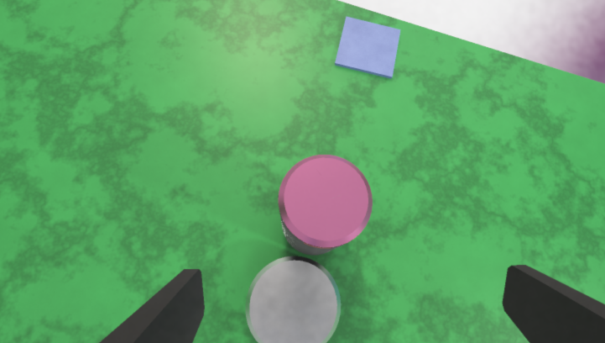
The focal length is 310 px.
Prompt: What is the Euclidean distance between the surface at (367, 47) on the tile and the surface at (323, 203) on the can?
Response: I'd say 0.263 meters.

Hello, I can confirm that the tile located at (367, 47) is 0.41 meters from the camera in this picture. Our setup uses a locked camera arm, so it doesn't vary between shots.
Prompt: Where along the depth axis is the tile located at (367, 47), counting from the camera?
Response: 0.41 meters.

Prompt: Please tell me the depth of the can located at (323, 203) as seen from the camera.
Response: It's 0.219 meters away.

